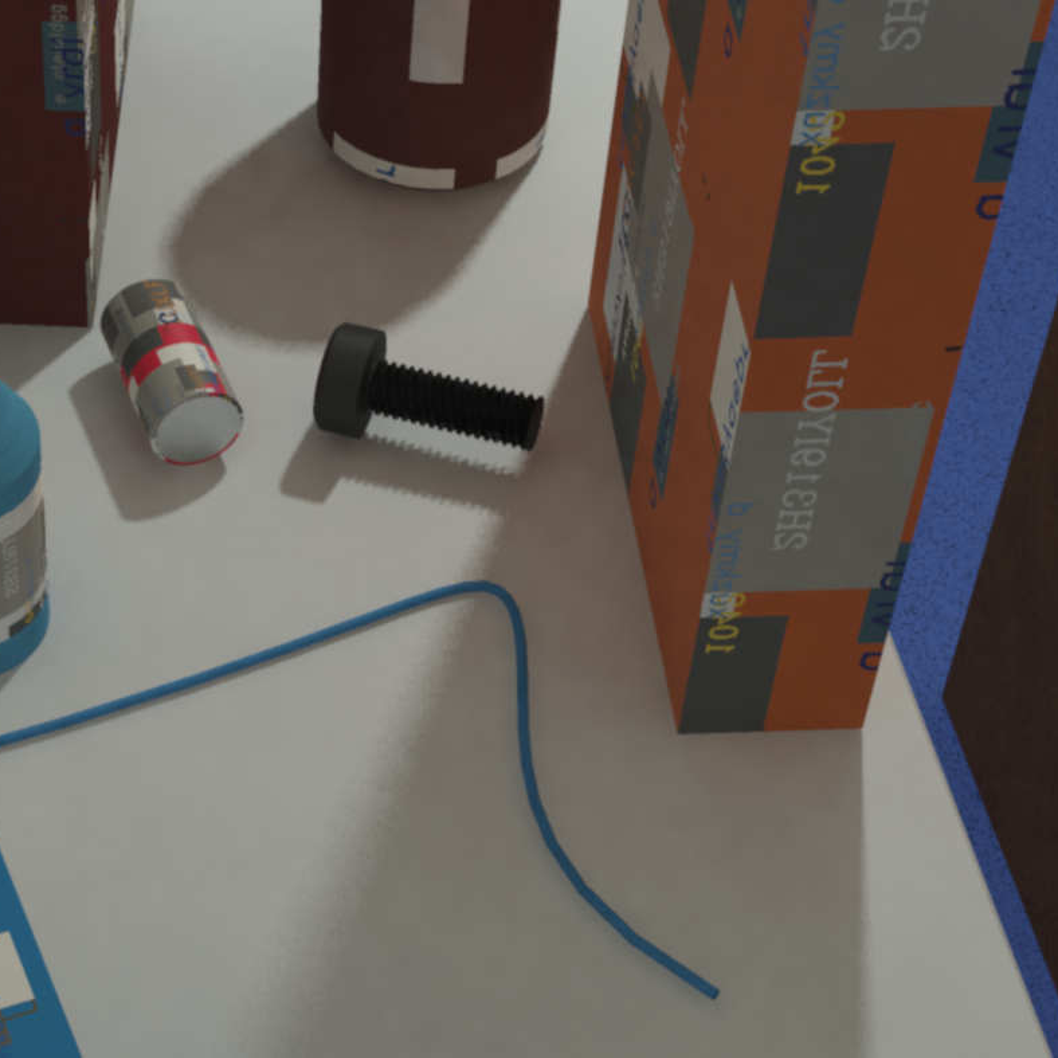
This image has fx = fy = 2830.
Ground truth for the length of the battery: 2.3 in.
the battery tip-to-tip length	2.3 in
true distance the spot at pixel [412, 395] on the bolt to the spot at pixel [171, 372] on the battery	2.8 in
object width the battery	1.1 in
